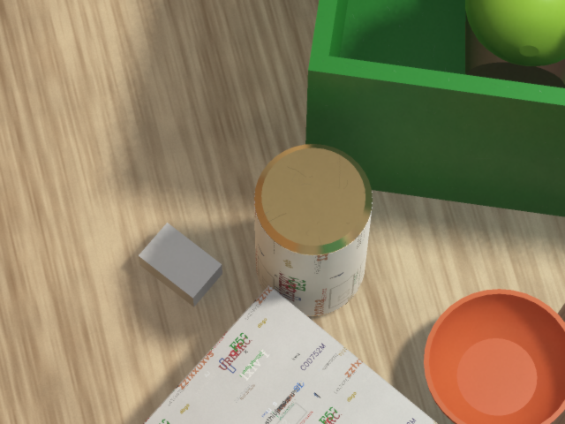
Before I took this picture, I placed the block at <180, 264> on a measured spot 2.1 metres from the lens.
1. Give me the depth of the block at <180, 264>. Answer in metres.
2.1
